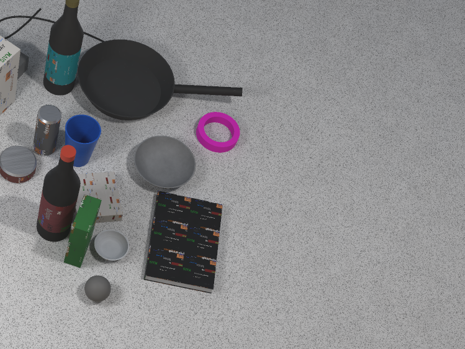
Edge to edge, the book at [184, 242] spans 15 centimeters.
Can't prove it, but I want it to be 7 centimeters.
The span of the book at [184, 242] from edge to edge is 15 centimeters.
